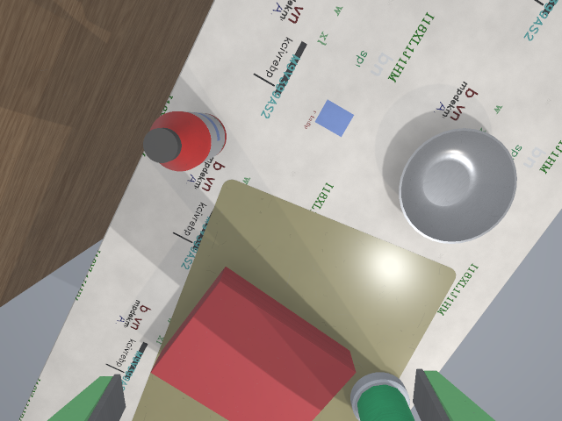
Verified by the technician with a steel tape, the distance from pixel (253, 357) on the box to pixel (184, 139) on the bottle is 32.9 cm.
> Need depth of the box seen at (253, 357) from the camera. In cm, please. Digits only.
53.2
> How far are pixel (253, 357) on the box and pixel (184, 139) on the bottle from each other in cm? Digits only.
32.9
